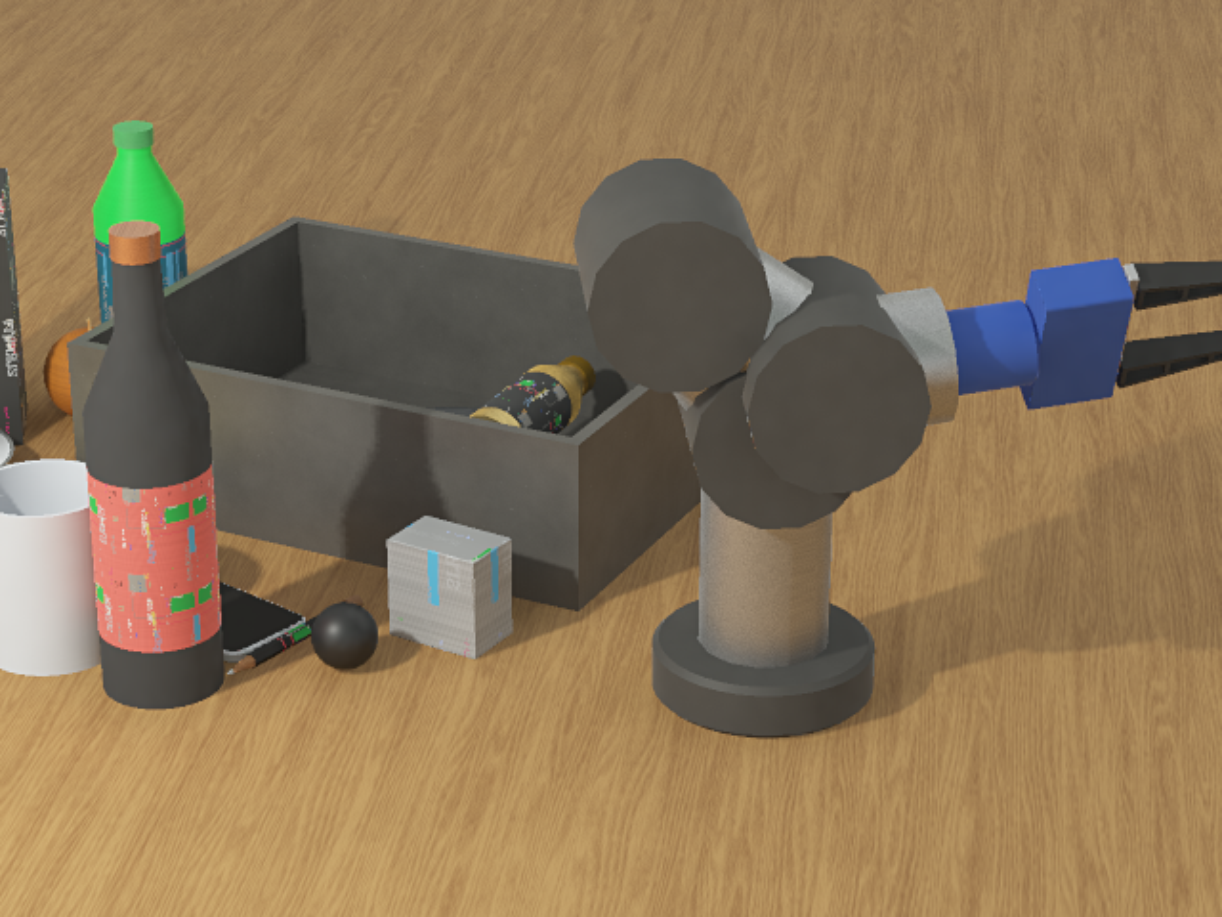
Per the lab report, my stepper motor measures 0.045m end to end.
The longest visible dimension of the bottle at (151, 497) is 0.31m.
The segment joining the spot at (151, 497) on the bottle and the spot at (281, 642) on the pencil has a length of 0.17m.
